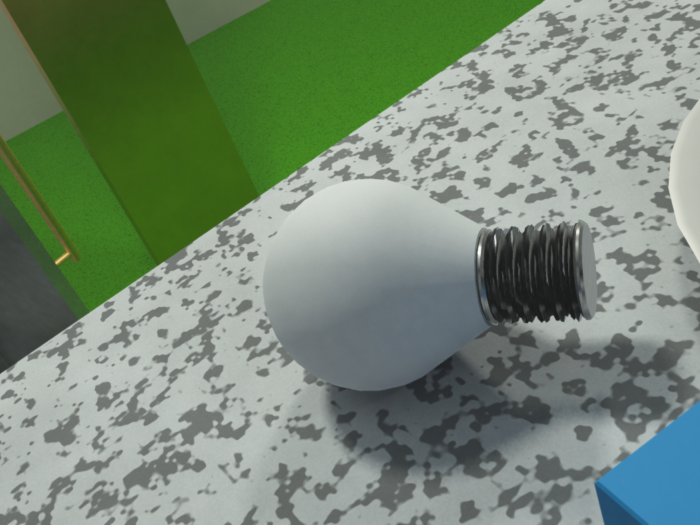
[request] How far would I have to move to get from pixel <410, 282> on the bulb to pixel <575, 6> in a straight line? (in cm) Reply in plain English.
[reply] About 24 cm apart.
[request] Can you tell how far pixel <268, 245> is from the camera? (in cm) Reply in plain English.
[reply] About 32 cm from the camera.
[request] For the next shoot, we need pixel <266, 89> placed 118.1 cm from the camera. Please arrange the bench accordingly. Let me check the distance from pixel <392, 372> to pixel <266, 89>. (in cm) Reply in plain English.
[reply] 204.7 cm or so.
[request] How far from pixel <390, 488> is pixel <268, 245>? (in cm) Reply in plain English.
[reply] I'd say 13 cm.
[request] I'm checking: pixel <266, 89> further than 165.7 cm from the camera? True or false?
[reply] true
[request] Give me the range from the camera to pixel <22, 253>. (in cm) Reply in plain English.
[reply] I'd say 81.5 cm.
